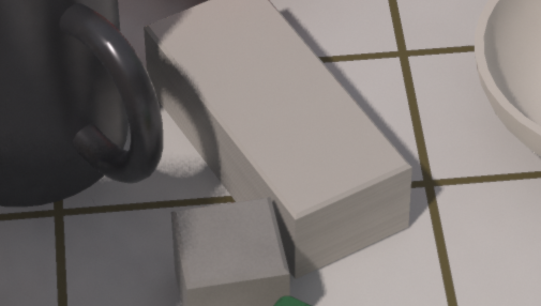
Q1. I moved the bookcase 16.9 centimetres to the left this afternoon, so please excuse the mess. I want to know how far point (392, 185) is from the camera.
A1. 66.3 centimetres

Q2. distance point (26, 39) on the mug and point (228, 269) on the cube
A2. 9 centimetres

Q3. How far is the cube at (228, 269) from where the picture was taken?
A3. 63.4 centimetres

